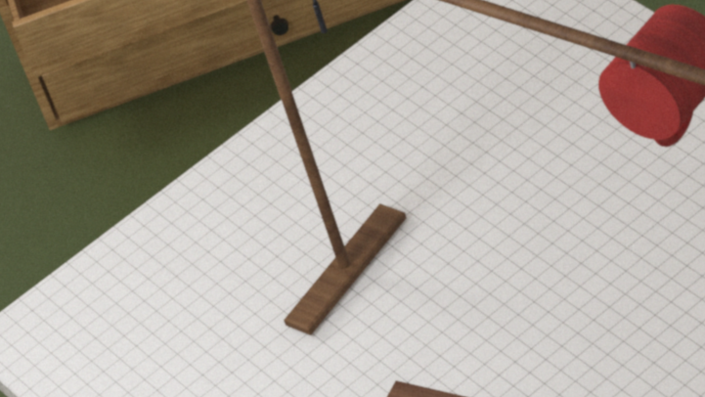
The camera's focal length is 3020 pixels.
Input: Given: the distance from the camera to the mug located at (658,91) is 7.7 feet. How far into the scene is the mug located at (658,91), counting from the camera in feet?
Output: 7.7 feet
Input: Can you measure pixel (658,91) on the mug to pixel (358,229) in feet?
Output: 2 feet
